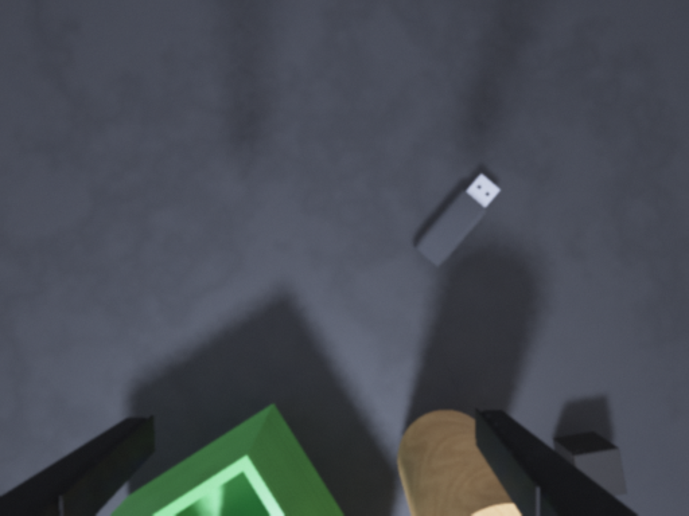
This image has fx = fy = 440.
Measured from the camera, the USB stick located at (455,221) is 8.3 inches away.
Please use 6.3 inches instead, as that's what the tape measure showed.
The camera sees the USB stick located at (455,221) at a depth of 6.3 inches.
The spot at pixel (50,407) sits 6.5 inches from the camera.
